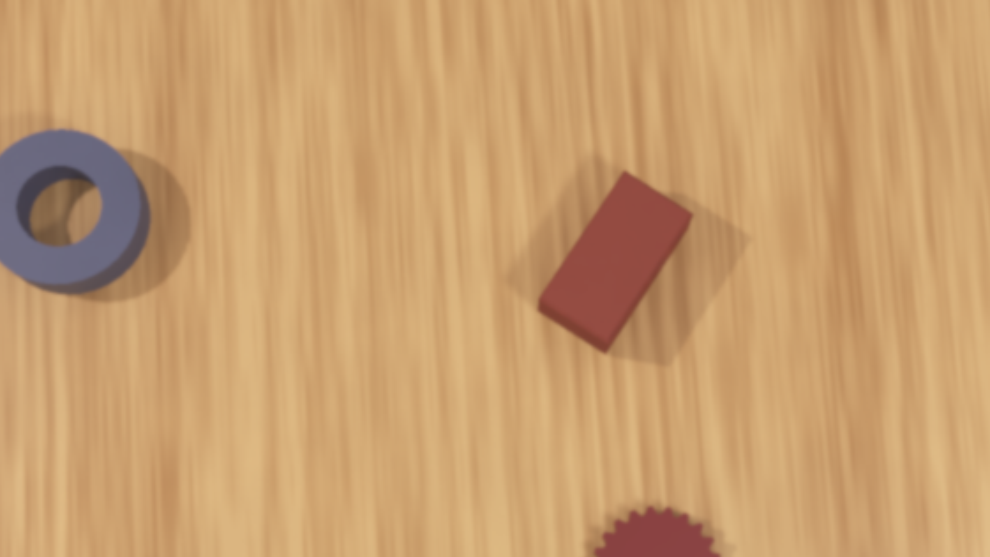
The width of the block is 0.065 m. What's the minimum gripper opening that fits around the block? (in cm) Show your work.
Real size = 6.5 cm (given)
So the width is 6.5 cm.
